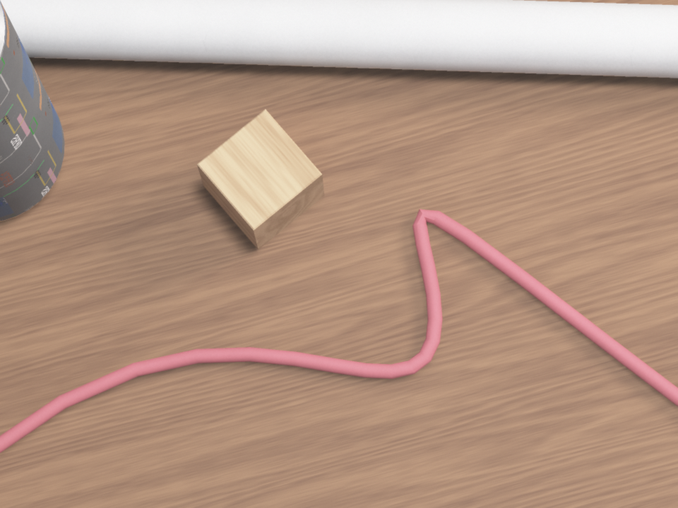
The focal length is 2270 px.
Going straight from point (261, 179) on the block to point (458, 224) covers 7.1 centimeters.
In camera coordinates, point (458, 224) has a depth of 77.3 centimeters.
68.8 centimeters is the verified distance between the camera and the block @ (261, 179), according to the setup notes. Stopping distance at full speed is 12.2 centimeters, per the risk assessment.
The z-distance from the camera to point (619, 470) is 69.3 centimeters.
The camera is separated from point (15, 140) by 65.2 centimeters.
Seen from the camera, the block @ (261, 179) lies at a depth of 68.8 centimeters.
